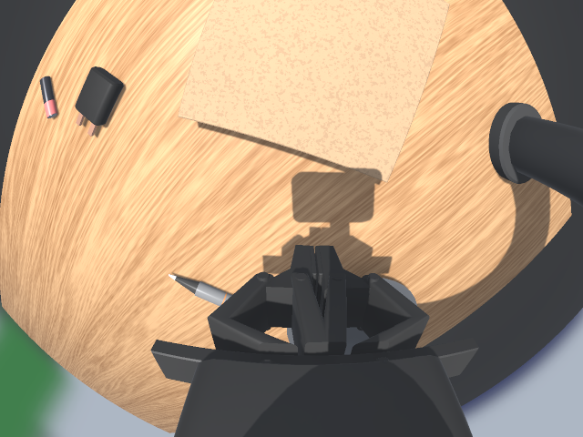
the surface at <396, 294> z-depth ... 3.5 inches
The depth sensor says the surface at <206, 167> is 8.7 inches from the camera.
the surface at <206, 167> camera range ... 8.7 inches
